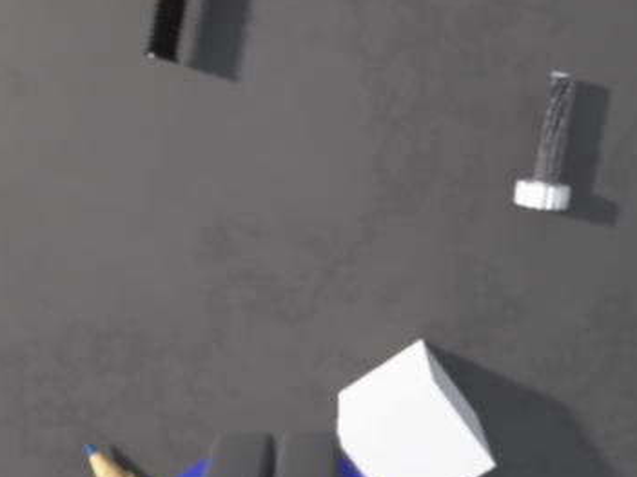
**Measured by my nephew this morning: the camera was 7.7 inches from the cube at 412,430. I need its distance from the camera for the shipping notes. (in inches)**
7.7

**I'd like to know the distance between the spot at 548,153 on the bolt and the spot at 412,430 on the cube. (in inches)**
3.2

